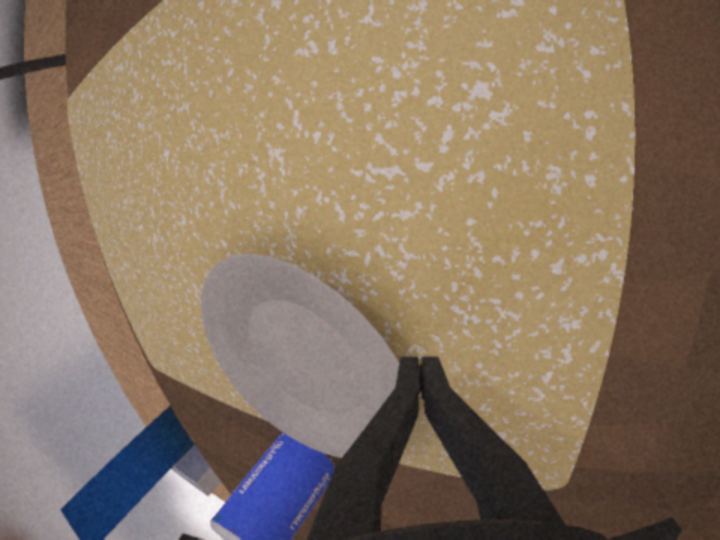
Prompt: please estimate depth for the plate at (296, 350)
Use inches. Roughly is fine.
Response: I'd estimate 10 inches.

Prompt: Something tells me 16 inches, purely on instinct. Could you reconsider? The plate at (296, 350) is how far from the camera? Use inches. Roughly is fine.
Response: 10 inches, roughly.

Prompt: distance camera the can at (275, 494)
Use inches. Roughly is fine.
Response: 10 inches from the camera.

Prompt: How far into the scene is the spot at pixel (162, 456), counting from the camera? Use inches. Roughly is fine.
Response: The depth is 74 inches.

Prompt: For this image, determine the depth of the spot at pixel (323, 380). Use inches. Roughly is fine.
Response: Somewhere near 10 inches.

